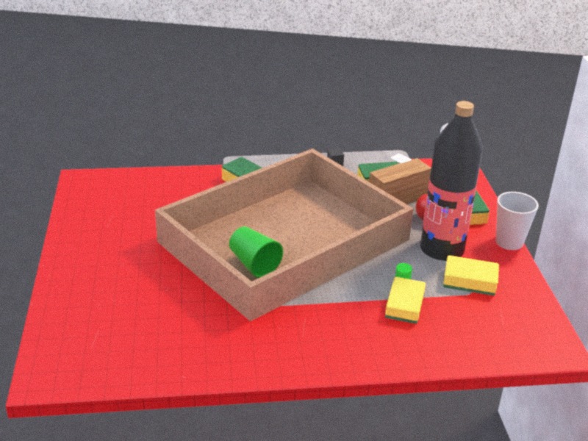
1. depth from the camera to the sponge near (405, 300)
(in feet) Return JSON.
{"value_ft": 4.8}
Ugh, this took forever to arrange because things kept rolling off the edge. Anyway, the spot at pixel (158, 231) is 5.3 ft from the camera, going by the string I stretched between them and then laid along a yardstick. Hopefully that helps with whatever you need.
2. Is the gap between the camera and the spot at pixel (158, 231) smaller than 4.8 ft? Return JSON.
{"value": false}
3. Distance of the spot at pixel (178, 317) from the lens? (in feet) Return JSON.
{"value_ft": 4.8}
